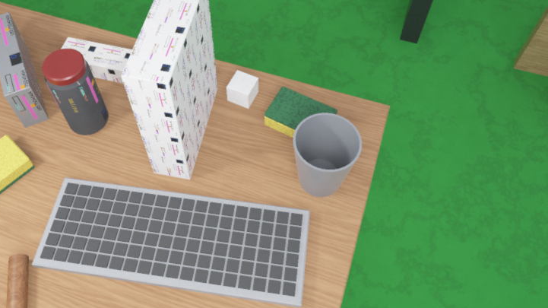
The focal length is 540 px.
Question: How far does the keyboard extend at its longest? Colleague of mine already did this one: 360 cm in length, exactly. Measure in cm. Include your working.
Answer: 360 cm can't be right, so I'll go by the picture.
Distance from the camera ≈ 72.5 cm
Edges: (48, 222), (305, 259)
Span in pixels = √((305 - 48)² + (259 - 222)²) = 260 px
Actual span = distance from the camera · span in pixels / focal length = 72.5 · 260 / 540 = 34.9 cm
